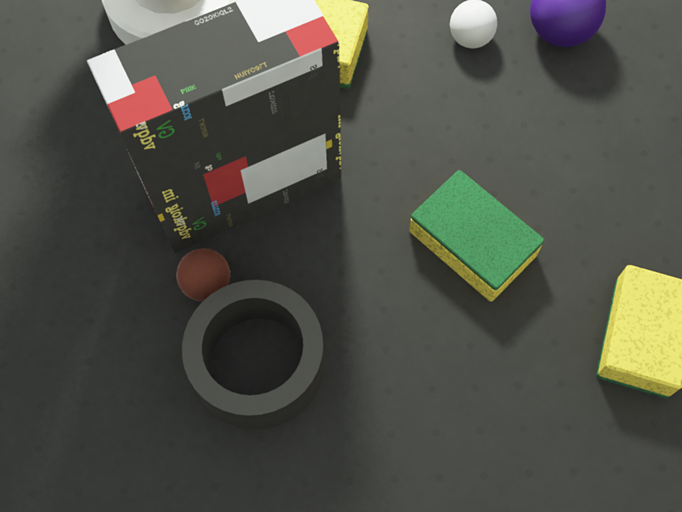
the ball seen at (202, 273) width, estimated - 1.6 inches
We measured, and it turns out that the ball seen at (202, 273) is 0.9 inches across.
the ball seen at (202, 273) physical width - 0.9 inches
